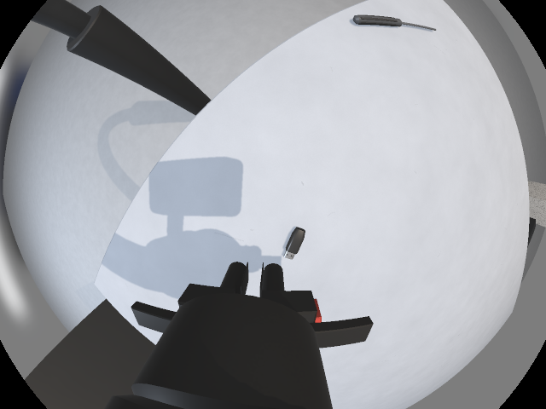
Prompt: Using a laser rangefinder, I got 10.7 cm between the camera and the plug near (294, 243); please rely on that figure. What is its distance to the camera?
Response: 10.7 cm.

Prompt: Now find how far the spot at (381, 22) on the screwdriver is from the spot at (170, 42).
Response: Roughly 82.3 cm.

